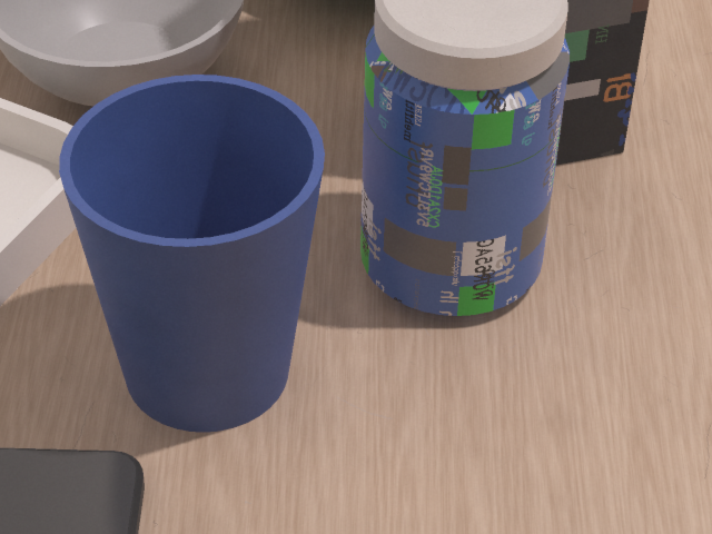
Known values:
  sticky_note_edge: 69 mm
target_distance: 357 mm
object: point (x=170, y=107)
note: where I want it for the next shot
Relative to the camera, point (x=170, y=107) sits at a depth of 479 mm.
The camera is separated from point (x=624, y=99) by 573 mm.
